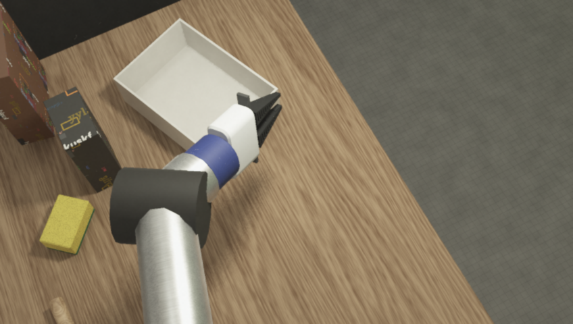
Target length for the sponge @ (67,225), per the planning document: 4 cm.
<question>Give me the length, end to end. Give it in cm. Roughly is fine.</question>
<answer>9</answer>
